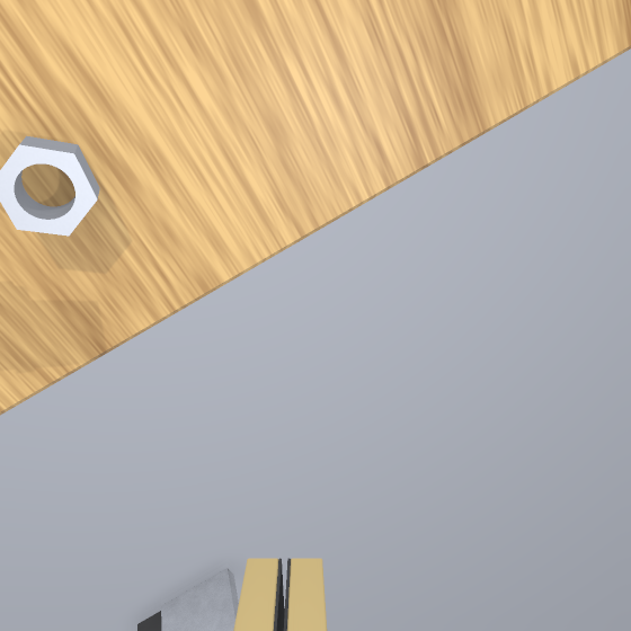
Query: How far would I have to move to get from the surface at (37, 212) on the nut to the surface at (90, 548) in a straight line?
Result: around 1.428 m
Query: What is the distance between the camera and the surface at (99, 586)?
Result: around 1.484 m
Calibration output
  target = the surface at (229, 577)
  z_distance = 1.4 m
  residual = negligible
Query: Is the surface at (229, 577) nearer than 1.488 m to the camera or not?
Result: yes
